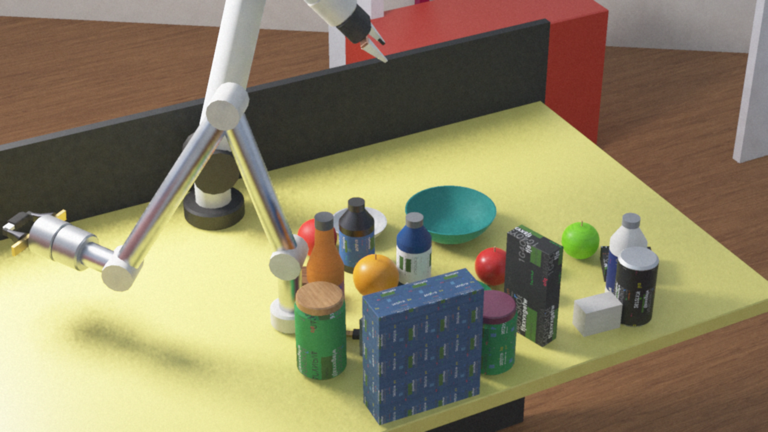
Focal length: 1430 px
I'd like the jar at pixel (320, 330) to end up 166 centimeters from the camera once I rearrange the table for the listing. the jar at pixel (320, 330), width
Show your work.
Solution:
Distance ≈ 221.8 cm
Endpoints: (295, 331), (346, 329)
Apparent size = √((346 - 295)² + (331 - 329)²) = 51 px
Real size = distance × apparent size / focal length = 221.8 × 51 / 1430 = 7.9 cm
